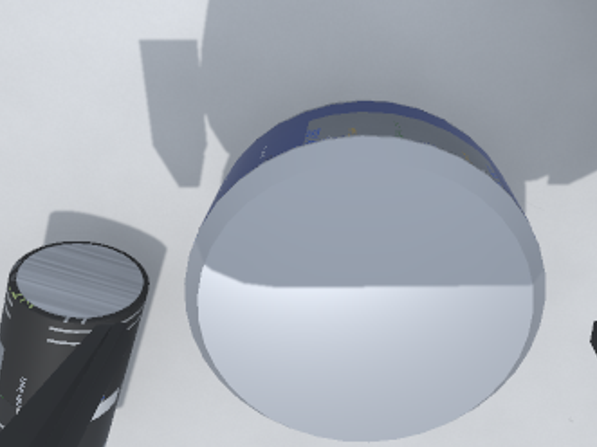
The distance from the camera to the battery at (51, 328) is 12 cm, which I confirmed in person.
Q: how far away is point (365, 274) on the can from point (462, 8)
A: roughly 6 cm
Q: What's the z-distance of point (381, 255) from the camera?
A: roughly 10 cm
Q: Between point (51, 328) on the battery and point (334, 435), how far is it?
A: roughly 6 cm
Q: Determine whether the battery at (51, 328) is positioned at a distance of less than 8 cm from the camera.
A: no
